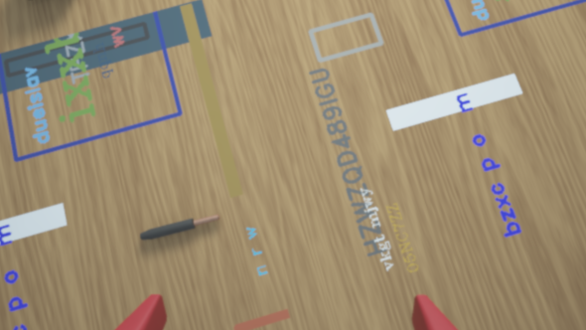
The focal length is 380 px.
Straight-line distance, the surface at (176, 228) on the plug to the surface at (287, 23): 0.17 metres.
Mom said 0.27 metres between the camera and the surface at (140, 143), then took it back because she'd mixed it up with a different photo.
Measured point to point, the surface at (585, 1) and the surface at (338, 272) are 0.276 metres apart.
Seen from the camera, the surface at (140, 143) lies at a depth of 0.274 metres.
